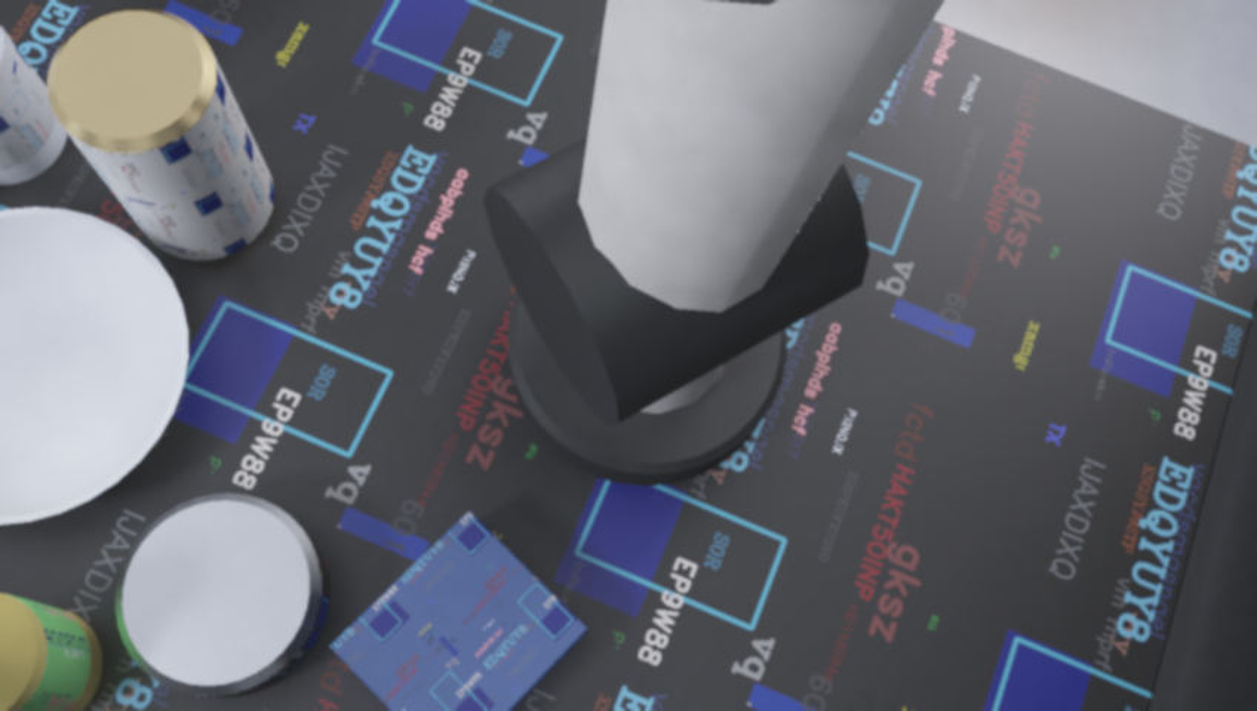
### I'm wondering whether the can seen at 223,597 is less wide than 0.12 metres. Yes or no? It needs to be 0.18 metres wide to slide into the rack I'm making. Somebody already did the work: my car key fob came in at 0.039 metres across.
Yes.

